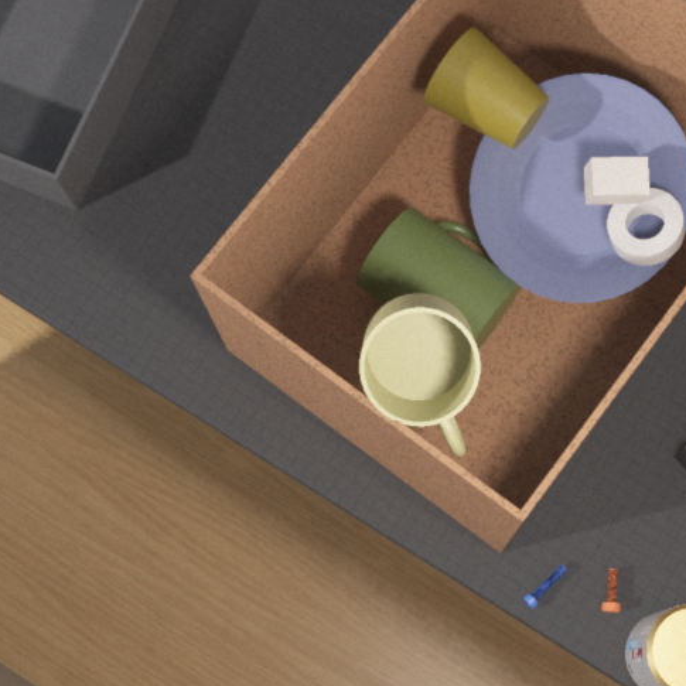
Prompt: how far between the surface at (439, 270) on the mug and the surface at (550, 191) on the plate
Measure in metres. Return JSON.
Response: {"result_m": 0.119}

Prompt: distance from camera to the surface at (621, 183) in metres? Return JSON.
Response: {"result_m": 1.058}

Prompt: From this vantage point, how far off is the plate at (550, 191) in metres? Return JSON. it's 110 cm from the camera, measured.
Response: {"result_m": 1.1}

